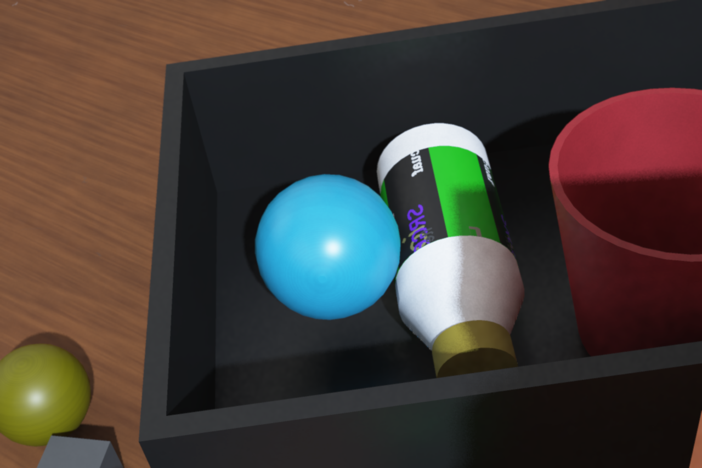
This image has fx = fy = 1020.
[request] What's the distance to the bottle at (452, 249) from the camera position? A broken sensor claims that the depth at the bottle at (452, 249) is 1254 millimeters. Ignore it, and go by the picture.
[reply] 387 millimeters
